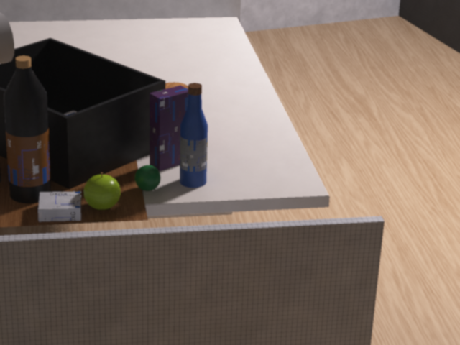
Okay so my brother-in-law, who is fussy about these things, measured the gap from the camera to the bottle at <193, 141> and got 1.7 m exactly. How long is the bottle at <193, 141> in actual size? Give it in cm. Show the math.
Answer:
Distance from the camera = 170.0 cm (from the question)
Opposite edges: (193, 83), (193, 187)
Span in pixels = 187 − 83 = 104 px
Focal length ≈ 1100 px
Actual span = distance from the camera × span in pixels ÷ focal length = 170.0 × 104 ÷ 1100 = 16.1 cm
